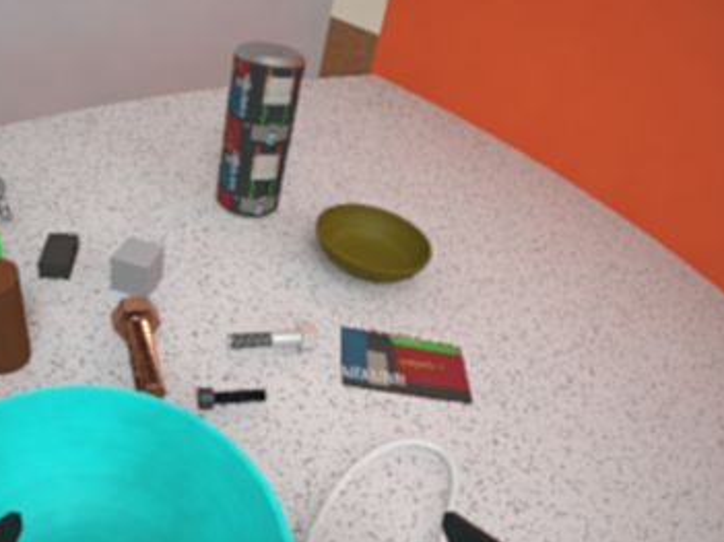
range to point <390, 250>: 0.45 m.
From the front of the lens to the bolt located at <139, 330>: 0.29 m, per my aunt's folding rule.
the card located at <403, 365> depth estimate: 0.35 m.
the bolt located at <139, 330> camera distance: 0.29 m.
